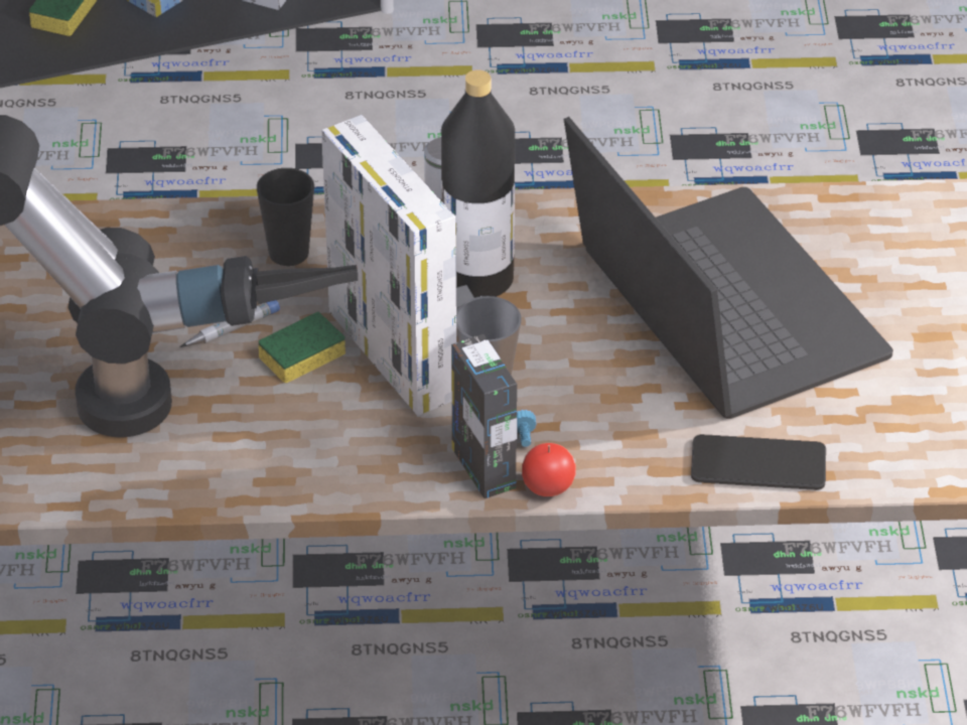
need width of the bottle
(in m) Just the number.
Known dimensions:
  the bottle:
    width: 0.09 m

0.09

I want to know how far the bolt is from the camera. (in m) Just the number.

3.98

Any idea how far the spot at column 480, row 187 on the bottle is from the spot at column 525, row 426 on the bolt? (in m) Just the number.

0.31

